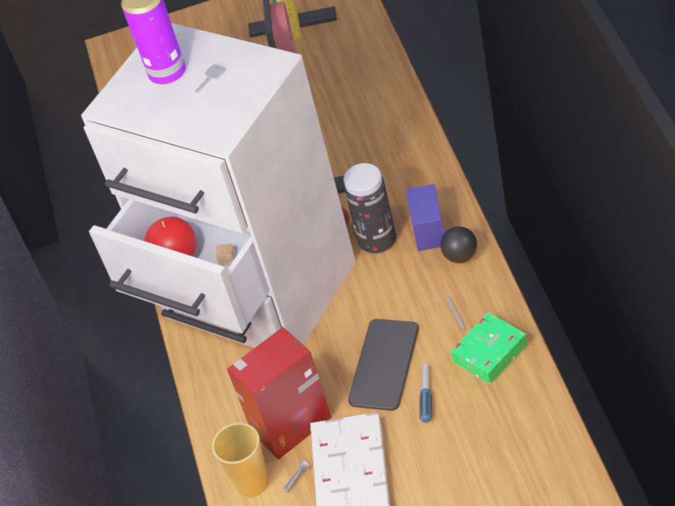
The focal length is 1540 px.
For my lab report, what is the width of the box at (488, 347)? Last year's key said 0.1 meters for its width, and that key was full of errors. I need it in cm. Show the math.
Distance: about 221.7 cm
Edge pixels: (467, 371), (510, 325)
Span in pixels = sqrt((510 - 467)^2 + (371 - 325)^2) = 63 px
Real span = distance * span in pixels / focal length = 221.7 * 63 / 1540 = 9.1 cm
